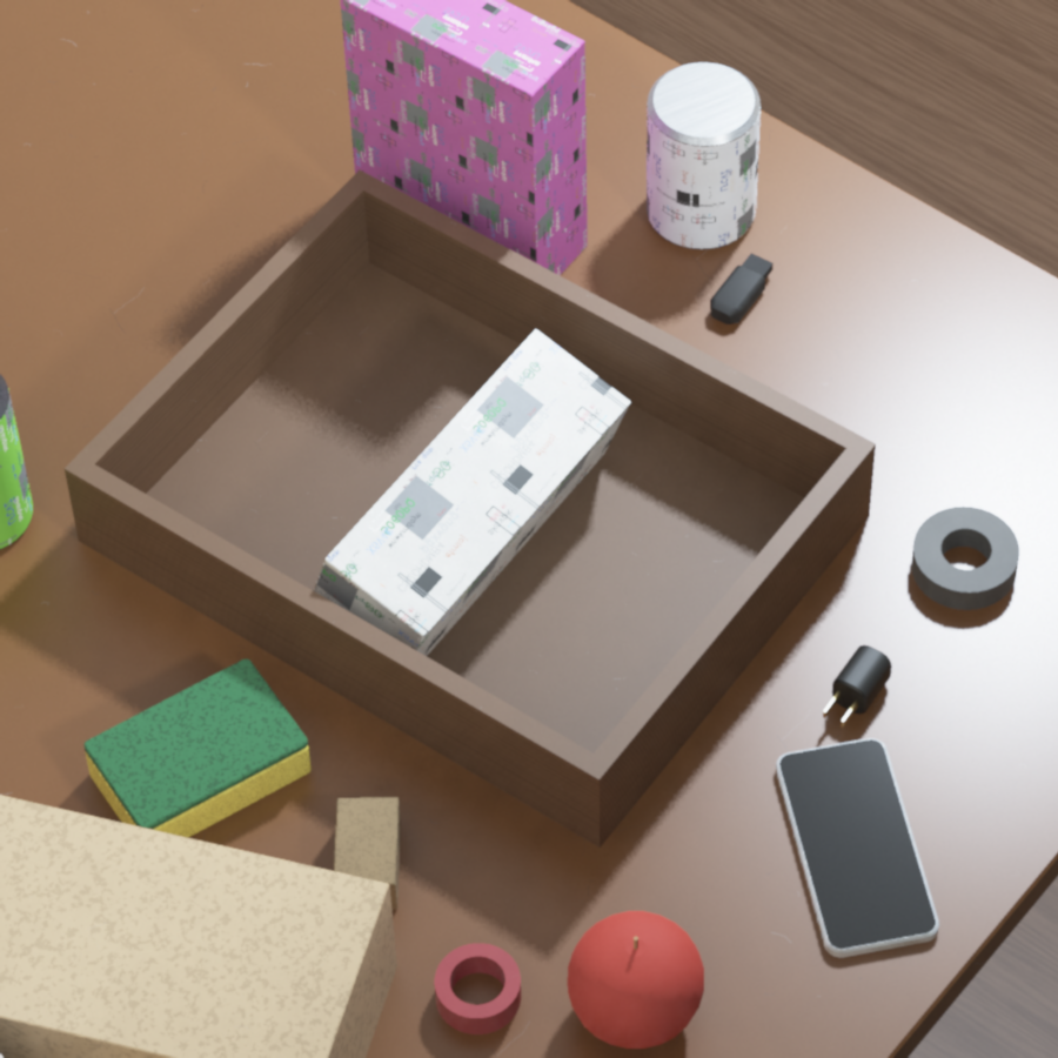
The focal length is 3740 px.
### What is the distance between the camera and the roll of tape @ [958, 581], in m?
Roughly 2.32 m from the viewpoint.

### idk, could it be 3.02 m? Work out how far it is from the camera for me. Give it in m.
Roughly 2.32 m.

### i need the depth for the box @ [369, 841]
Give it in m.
Looks like 2.19 m.

